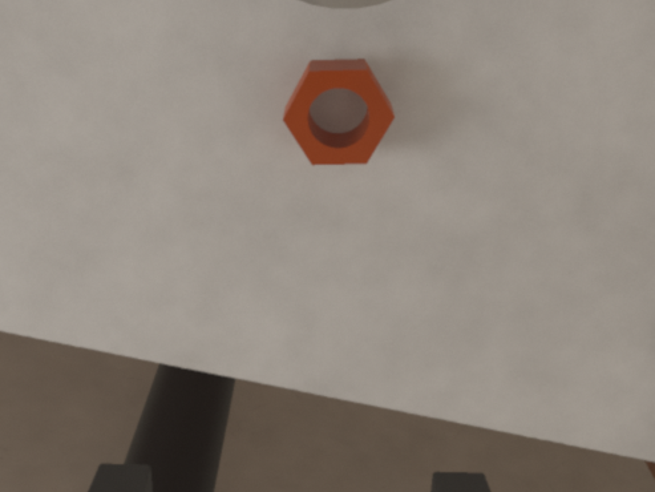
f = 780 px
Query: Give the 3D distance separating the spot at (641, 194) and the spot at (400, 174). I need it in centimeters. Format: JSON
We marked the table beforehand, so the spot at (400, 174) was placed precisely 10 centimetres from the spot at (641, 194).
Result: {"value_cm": 10}
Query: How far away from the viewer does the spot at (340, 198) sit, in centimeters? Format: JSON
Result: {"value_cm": 32.8}
